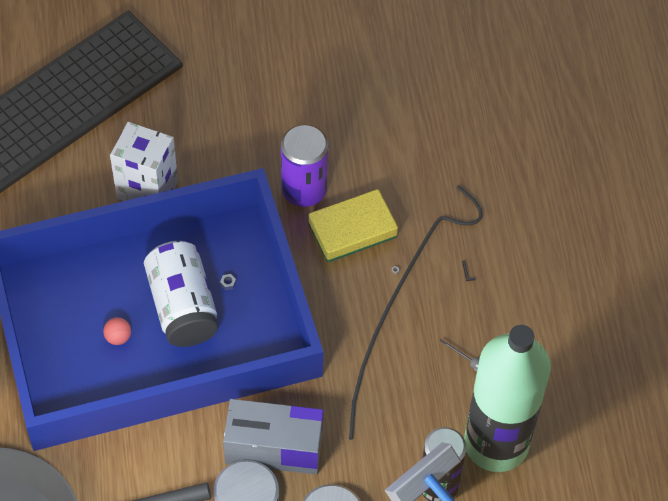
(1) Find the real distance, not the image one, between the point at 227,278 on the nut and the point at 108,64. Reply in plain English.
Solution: Close to 40 cm.
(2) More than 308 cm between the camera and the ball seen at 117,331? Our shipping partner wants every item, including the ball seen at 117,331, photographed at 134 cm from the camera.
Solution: No
